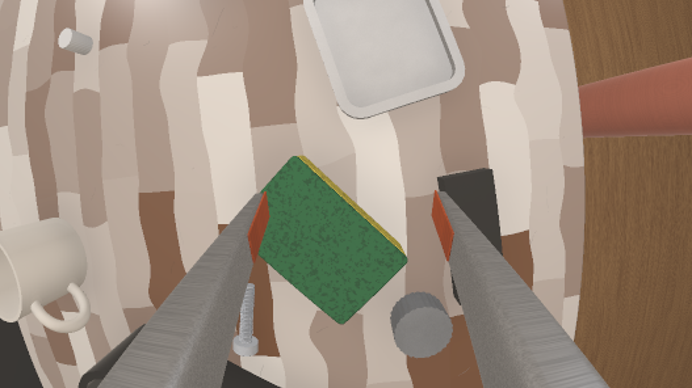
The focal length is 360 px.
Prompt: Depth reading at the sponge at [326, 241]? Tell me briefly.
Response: 21.3 cm.

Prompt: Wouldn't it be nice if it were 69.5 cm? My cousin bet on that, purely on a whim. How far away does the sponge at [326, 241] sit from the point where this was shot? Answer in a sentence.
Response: The depth is 21.3 cm.

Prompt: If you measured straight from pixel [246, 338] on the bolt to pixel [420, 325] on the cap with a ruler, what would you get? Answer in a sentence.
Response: It comes to 12.6 cm.

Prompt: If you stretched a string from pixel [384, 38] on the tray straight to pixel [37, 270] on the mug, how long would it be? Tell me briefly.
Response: Estimated: 30.5 cm.

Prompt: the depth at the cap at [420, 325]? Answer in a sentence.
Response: That's 22.9 cm.

